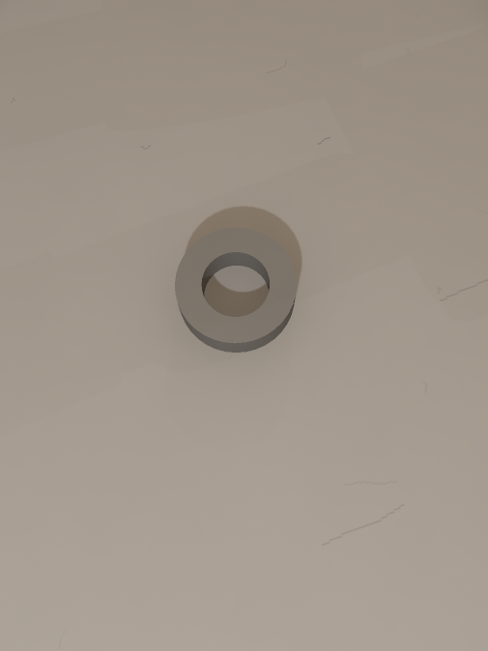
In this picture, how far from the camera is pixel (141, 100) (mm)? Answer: It's about 420 millimeters away.
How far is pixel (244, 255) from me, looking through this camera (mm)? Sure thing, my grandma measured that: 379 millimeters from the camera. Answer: Depth: 379 millimeters.
